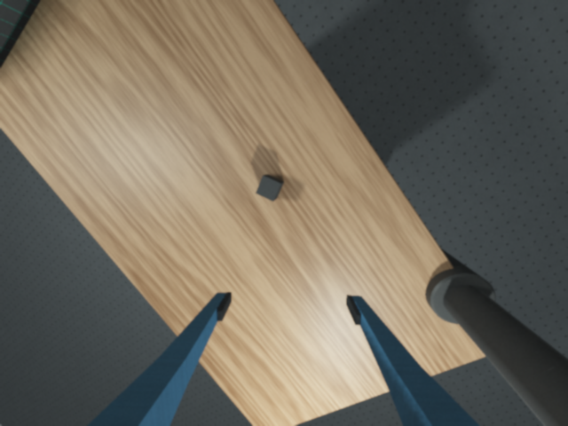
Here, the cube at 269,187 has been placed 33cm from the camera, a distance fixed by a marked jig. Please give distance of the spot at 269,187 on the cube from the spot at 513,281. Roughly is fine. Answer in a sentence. The direct distance between the spot at 269,187 on the cube and the spot at 513,281 works out to 163cm.
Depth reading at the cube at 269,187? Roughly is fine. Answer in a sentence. In camera coordinates, the cube at 269,187 has a depth of 33cm.
